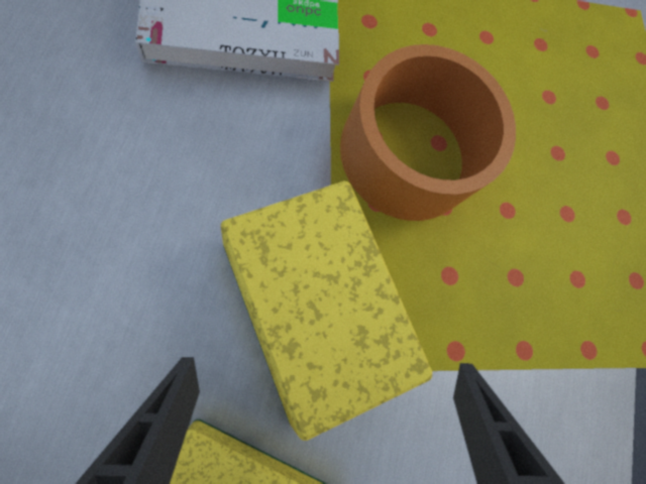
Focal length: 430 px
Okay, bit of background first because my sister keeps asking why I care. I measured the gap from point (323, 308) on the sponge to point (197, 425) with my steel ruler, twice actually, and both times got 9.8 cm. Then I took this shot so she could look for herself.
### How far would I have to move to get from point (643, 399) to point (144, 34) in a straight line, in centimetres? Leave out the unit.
93.2

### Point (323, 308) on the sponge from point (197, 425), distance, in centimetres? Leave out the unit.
9.8

